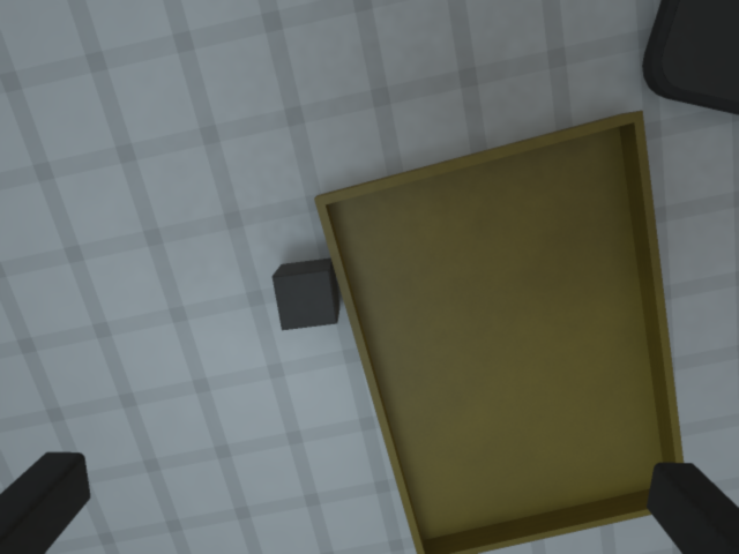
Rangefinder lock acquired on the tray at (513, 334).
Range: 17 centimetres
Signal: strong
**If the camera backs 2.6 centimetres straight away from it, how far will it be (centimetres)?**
That comes to 19.6 centimetres.

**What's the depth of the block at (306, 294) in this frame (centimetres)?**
The depth is 15 centimetres.

